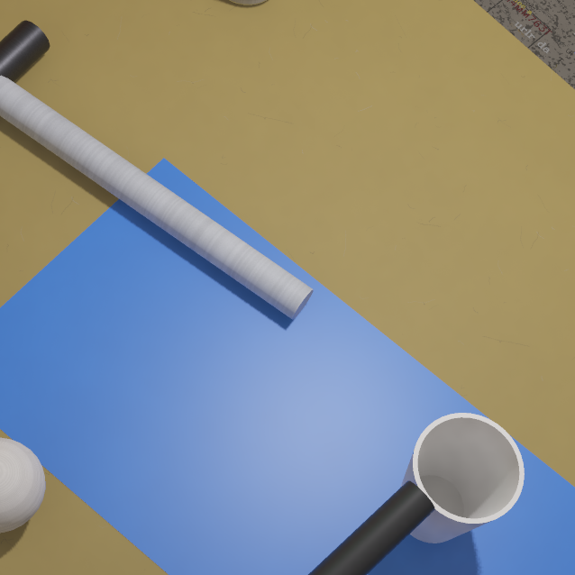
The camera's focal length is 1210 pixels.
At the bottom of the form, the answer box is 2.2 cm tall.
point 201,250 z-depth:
82.9 cm
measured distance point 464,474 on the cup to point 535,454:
6.7 cm
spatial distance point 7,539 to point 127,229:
22.8 cm
